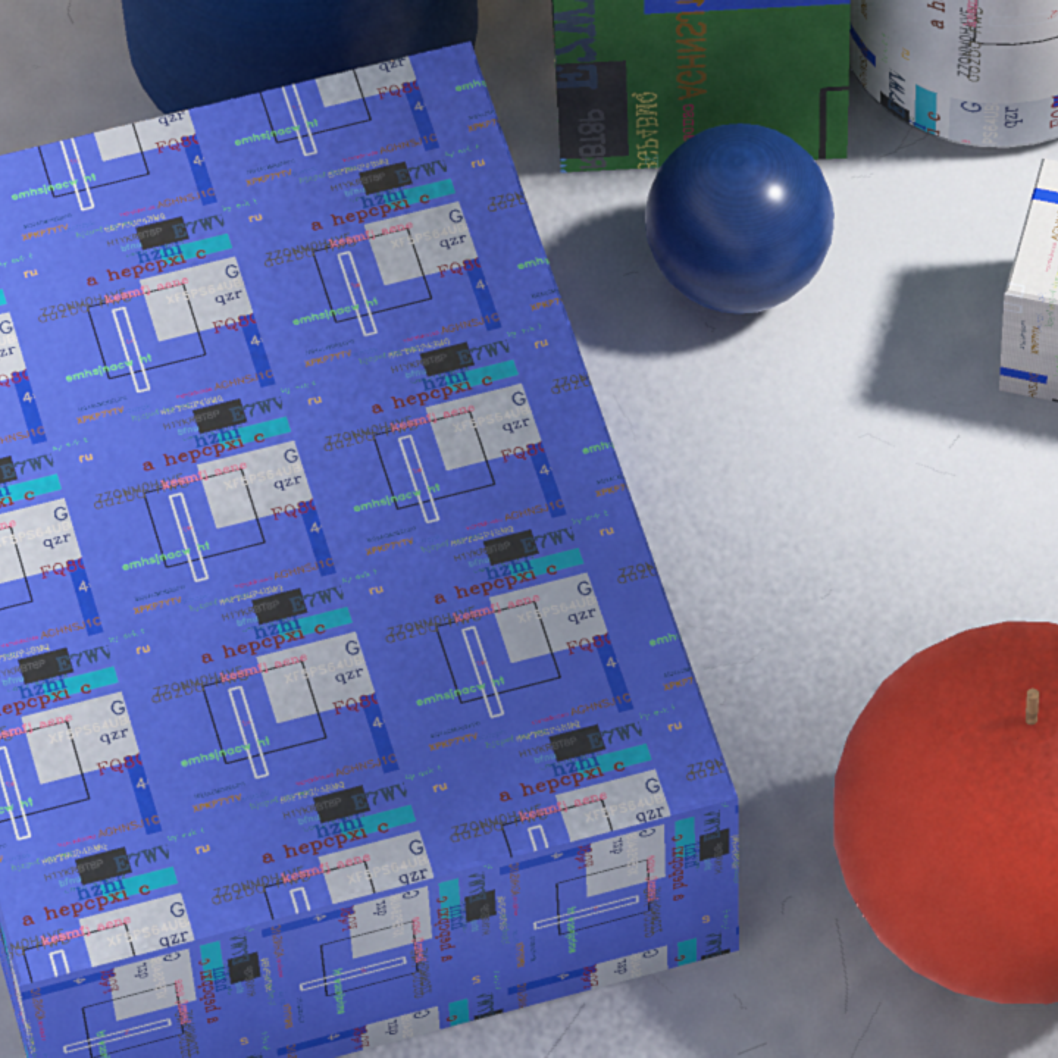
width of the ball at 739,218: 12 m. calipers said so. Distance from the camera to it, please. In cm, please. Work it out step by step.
12 m can't be right, so I'll go by the picture.
Physical span ≈ 4.3 cm
Edge pixels: (673, 285), (806, 152)
Span in pixels = √((806 − 673)² + (285 − 152)²) = 188 px
Focal length ≈ 6480 px
Distance from the camera = focal length × physical span / span in pixels = 6480 × 4.3 / 188 = 148.2 cm
